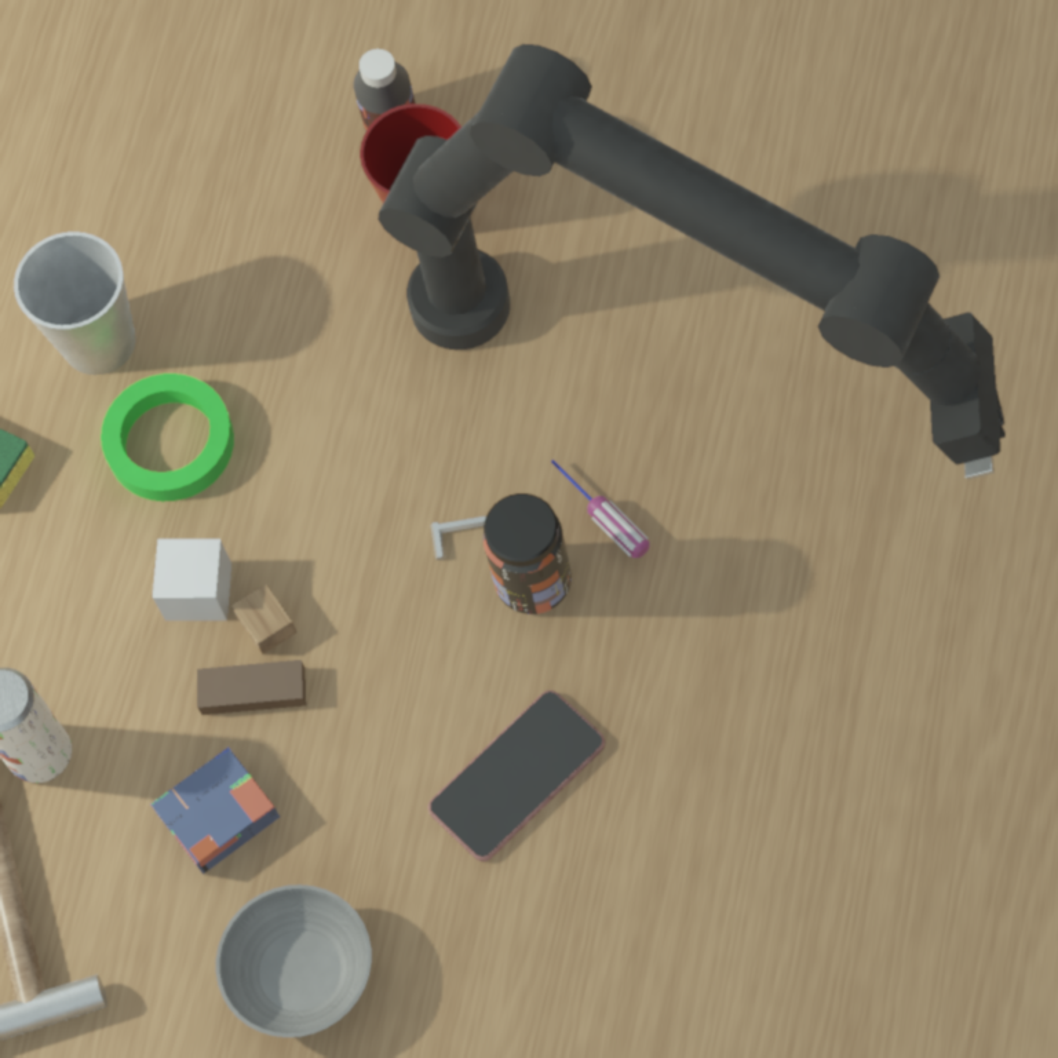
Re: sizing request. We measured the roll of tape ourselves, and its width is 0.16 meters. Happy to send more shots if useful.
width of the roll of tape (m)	0.16
